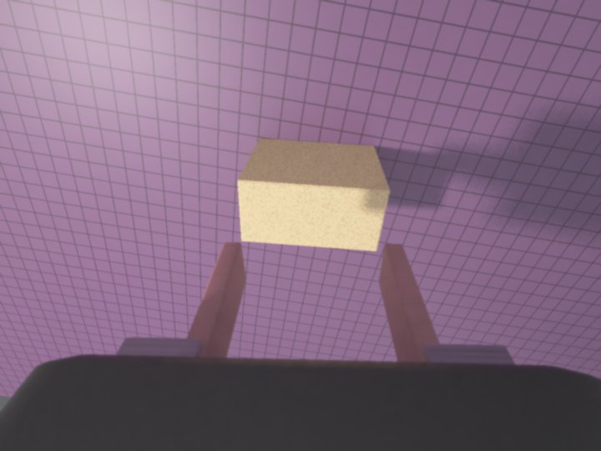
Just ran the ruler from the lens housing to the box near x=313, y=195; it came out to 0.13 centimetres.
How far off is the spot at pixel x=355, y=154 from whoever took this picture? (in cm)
18.9 centimetres from the camera.

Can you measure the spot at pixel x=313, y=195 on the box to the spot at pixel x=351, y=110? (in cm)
Looks like 7 centimetres.

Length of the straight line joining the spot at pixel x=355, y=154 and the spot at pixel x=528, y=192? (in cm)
Looks like 12.1 centimetres.

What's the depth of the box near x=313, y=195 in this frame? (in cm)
I think there's been a mix-up: it looks like 15.5 centimetres, not 0.13 centimetres.

